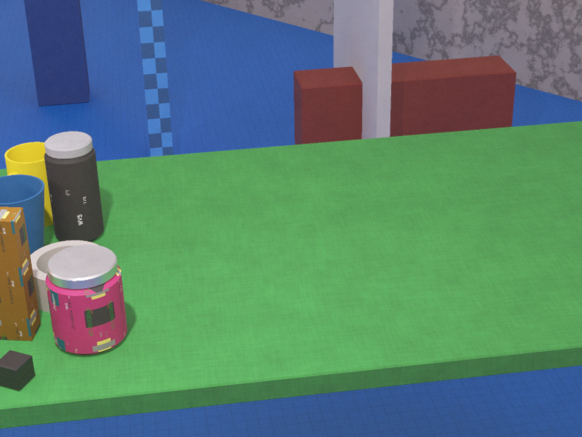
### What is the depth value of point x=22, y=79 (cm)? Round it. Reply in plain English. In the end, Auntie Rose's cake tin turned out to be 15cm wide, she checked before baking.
Close to 382cm.

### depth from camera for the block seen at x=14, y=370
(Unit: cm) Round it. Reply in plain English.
That's 115cm.

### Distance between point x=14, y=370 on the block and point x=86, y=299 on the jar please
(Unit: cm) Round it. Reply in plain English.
Looks like 11cm.

